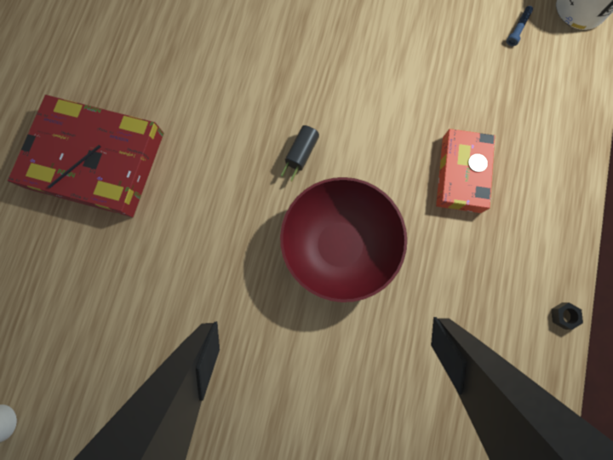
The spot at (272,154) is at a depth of 49 centimeters.
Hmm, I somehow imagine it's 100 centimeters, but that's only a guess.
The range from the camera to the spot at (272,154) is 49 centimeters.
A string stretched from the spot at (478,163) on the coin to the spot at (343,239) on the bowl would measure 18 centimeters.
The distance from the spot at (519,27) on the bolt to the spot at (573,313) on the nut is 36 centimeters.
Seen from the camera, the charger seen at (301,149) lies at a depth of 46 centimeters.
